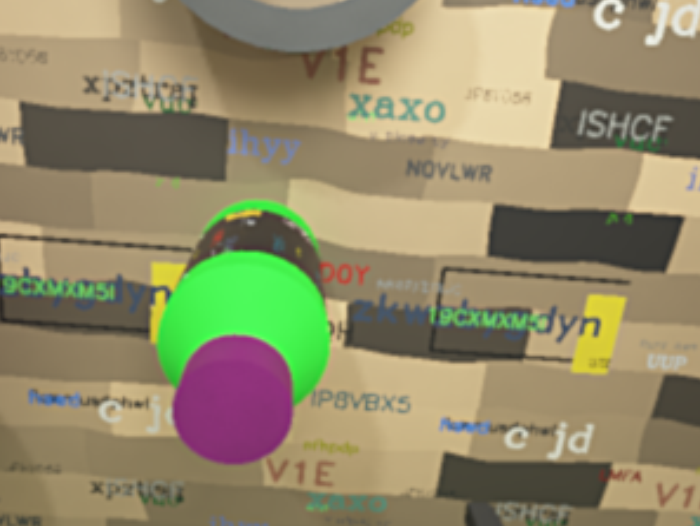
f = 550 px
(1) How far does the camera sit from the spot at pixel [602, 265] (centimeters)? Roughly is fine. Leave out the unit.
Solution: 26
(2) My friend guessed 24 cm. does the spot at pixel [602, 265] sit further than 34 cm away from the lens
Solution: No.
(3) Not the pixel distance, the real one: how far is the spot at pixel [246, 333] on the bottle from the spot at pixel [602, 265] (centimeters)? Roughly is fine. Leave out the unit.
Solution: 18
